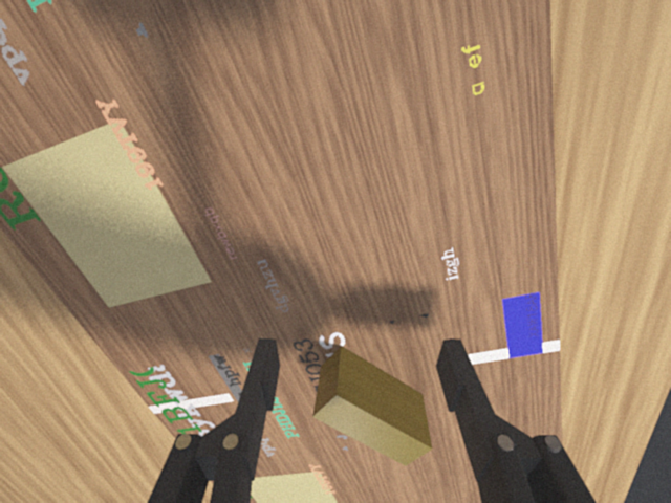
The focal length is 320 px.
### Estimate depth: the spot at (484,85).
0.121 m

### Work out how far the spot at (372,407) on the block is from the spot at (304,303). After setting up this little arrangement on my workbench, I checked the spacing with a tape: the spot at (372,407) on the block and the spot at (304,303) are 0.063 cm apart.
Roughly 0.063 m. The 0.063 cm figure must have the wrong number or unit.

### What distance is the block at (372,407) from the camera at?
0.165 m

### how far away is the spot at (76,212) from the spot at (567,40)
0.223 m

